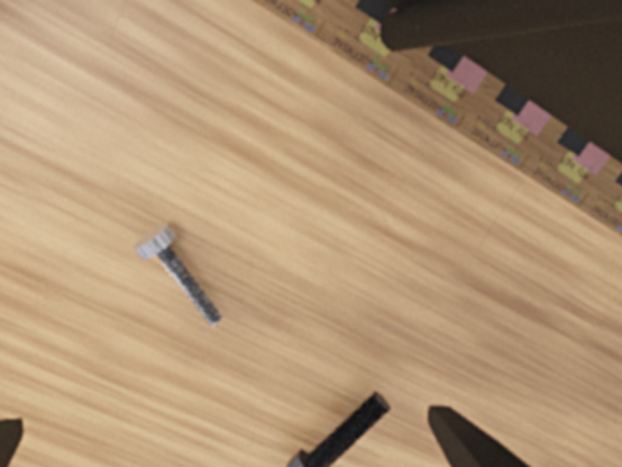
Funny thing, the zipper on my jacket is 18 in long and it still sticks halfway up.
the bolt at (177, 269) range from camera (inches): 7.9
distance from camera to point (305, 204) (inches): 8.5
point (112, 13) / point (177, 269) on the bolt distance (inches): 4.5
